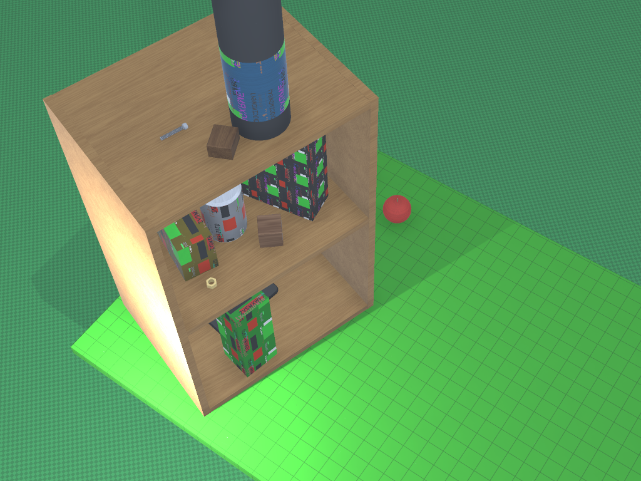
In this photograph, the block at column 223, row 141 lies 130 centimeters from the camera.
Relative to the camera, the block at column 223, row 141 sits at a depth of 130 centimeters.
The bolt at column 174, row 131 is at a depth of 133.9 centimeters.
